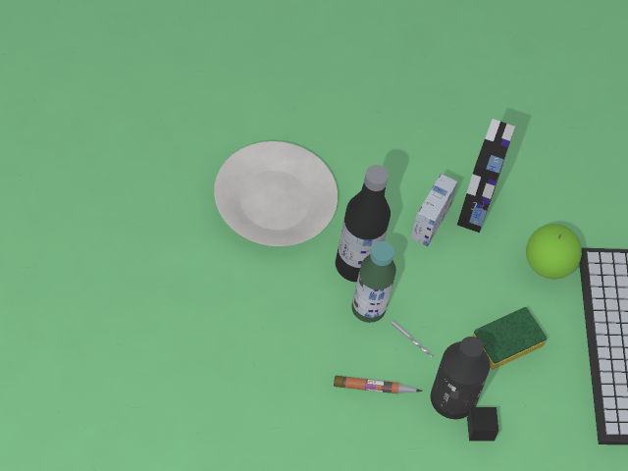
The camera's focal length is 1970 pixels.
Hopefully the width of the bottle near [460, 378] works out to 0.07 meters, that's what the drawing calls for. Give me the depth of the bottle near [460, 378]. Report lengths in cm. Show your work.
Actual span ≈ 6.1 cm
Edge pixels: (438, 369), (482, 385)
Apparent span = √((482 − 438)² + (385 − 369)²) = 47 px
Distance from the camera = focal length × actual span / apparent span = 1970 × 6.1 / 47 = 255.7 cm
